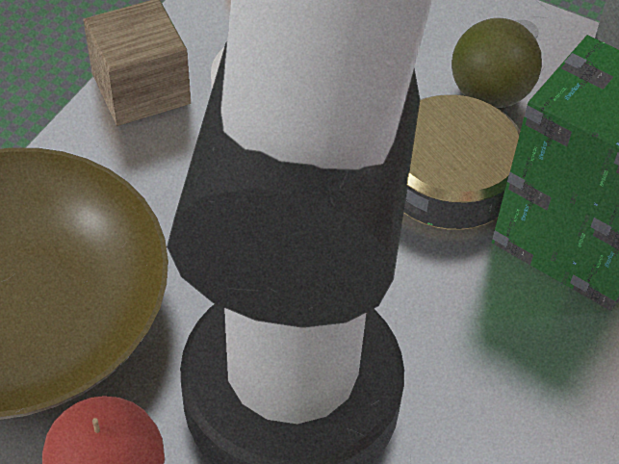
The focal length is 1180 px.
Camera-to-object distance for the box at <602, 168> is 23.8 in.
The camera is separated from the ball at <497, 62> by 28.6 in.
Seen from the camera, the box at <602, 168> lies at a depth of 23.8 in.
